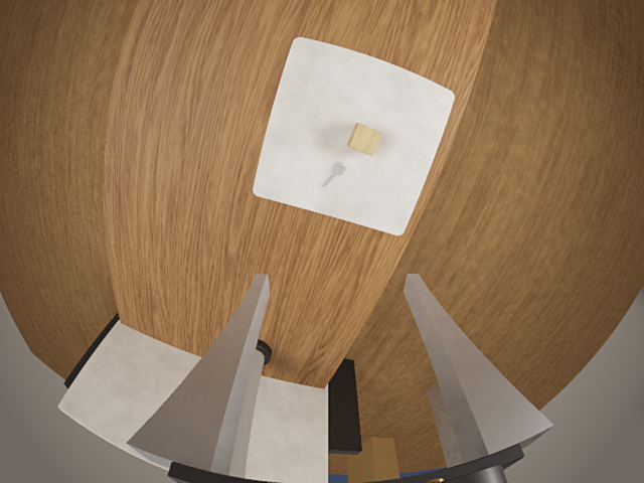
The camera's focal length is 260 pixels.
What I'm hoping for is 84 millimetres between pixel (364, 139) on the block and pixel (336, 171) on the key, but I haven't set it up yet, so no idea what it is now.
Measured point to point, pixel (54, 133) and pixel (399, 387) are 3134 millimetres apart.
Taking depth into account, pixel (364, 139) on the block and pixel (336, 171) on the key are 73 millimetres apart.
